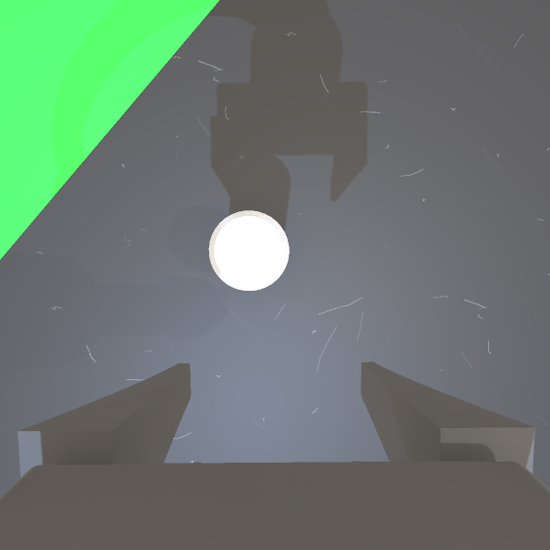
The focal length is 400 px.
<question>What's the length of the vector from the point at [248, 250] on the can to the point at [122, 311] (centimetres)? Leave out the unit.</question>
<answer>19.7</answer>
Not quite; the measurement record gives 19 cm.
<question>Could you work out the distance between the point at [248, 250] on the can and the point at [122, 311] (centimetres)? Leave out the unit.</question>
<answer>19</answer>
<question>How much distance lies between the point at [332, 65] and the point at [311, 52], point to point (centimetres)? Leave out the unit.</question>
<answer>2.2</answer>
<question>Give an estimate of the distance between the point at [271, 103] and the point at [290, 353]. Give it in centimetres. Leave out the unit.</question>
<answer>23.6</answer>
